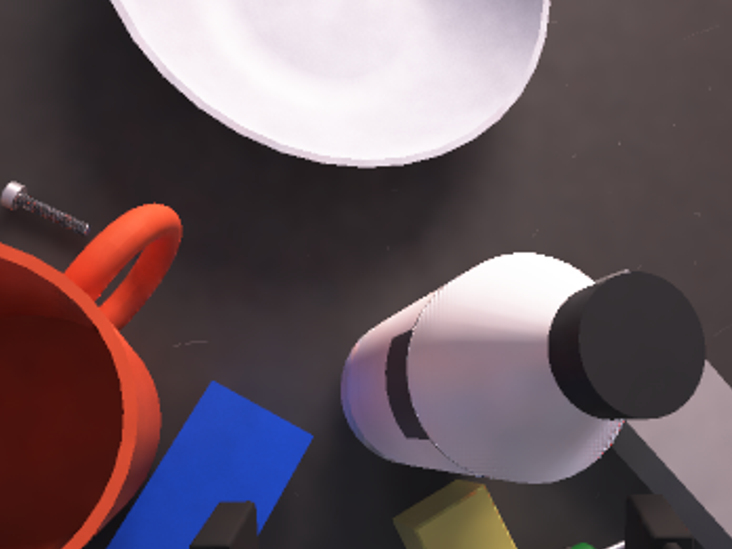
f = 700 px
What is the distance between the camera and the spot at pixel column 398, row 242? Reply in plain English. Somewhere near 30.1 cm.
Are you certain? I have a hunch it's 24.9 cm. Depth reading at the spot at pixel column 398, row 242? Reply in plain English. It's roughly 30.1 cm from the lens.
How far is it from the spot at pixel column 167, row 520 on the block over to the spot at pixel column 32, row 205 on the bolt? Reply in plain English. It's about 12.5 cm.
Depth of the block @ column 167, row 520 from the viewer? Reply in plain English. 21.8 cm or so.
